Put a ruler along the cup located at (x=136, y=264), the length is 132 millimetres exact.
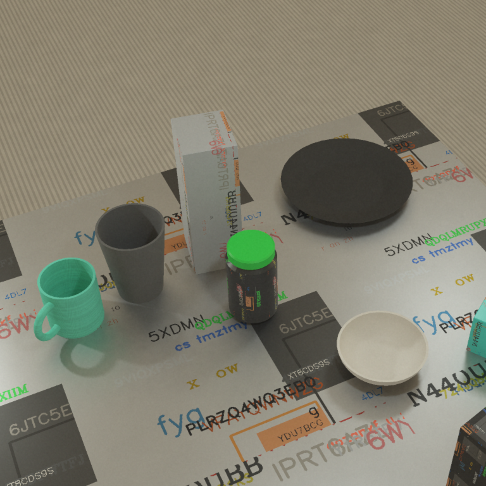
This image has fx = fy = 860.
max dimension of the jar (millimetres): 124
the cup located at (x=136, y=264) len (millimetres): 132
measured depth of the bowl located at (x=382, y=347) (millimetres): 1088
